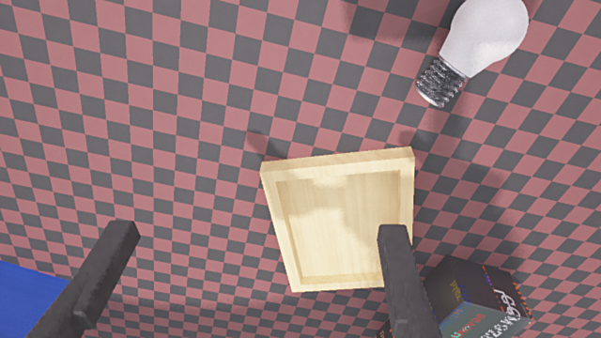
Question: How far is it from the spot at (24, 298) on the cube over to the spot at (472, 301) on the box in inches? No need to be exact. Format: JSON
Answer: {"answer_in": 12}

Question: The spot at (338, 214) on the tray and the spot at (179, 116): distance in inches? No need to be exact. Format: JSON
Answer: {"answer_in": 4}

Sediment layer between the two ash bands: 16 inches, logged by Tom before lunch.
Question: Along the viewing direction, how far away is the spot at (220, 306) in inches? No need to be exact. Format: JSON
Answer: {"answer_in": 11}

